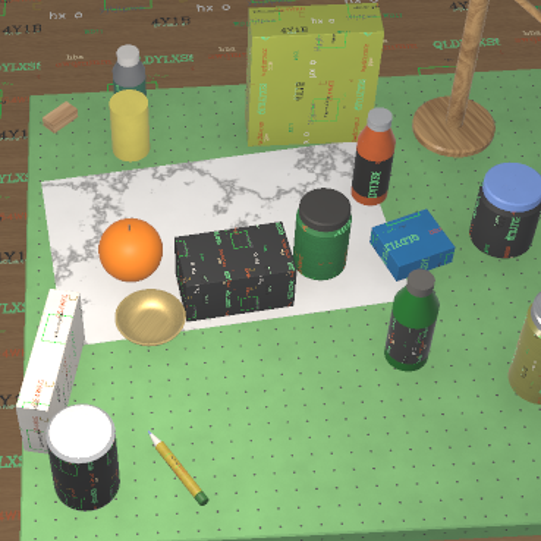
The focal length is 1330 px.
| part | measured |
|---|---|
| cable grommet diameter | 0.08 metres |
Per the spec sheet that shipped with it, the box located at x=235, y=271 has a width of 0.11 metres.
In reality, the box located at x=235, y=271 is 0.11 metres wide.
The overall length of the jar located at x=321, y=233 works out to 0.09 metres.
